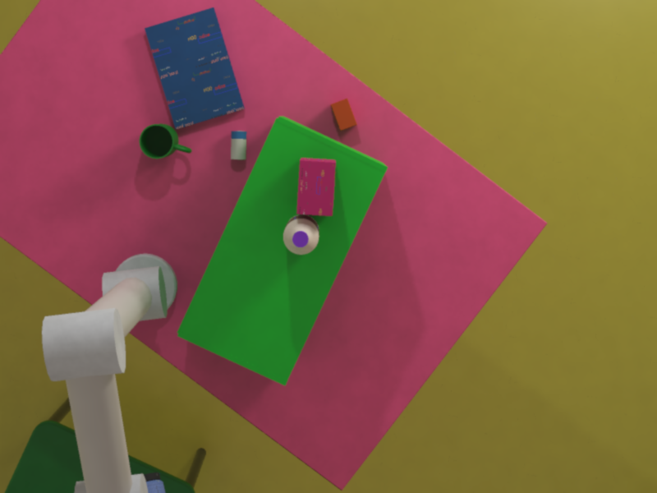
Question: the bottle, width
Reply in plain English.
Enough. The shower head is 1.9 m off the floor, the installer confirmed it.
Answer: It measures about 0.07 m.

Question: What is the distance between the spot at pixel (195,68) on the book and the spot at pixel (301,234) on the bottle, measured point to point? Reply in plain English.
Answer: It's about 0.63 m.

